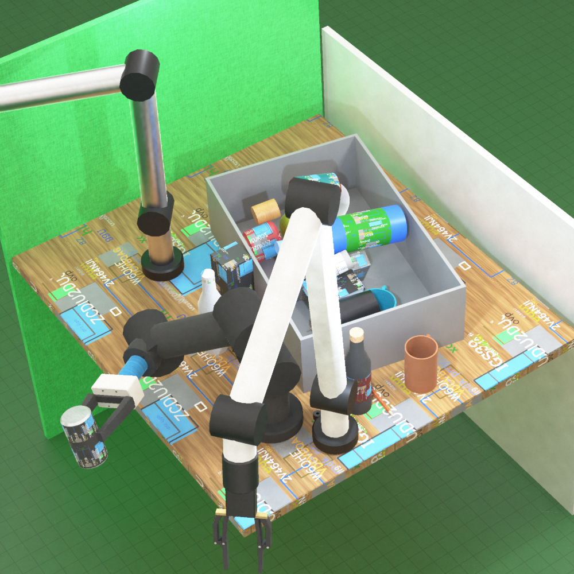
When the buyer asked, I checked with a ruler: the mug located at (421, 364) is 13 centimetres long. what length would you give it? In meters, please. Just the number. 0.13
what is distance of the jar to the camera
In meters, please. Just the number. 3.93
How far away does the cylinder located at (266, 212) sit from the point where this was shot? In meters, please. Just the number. 3.95
